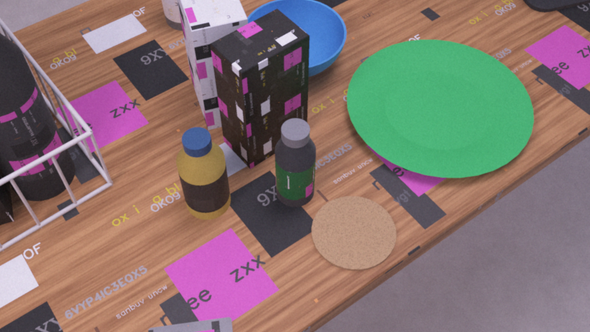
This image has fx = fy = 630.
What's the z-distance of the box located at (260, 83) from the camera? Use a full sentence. The range from the camera to the box located at (260, 83) is 0.67m.
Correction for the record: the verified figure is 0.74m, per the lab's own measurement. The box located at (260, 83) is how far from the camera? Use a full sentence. The z-distance from the camera to the box located at (260, 83) is 0.74m.
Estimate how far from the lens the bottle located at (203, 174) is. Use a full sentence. Measured from the camera, the bottle located at (203, 174) is 0.73m away.
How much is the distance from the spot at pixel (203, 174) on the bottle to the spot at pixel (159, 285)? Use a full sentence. A string stretched from the spot at pixel (203, 174) on the bottle to the spot at pixel (159, 285) would measure 0.14m.
